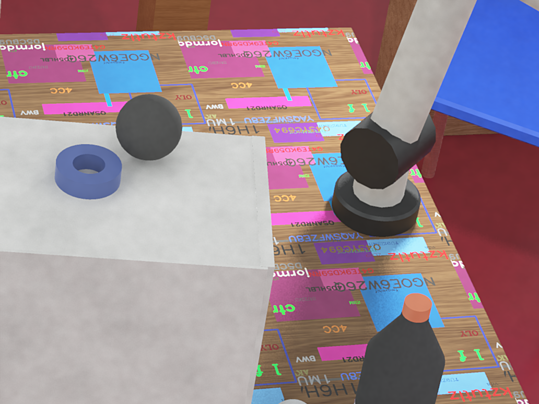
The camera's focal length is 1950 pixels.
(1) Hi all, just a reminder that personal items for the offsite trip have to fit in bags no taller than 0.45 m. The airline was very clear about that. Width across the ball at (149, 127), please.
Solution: Approximately 0.07 m
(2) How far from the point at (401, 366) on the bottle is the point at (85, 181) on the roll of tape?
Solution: Approximately 0.42 m
